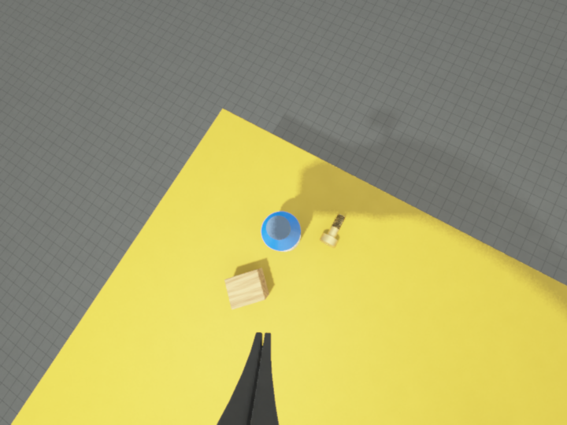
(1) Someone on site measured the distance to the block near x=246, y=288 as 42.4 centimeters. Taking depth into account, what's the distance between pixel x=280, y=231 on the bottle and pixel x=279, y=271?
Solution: 17.2 centimeters
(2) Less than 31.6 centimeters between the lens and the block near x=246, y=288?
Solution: no
